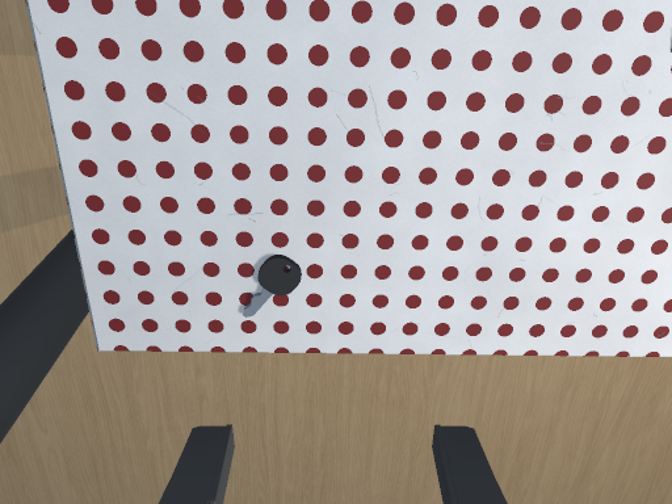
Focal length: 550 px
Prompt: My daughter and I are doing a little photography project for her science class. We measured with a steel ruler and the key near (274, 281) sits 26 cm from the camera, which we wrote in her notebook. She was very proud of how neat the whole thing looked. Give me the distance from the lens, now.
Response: 26 cm

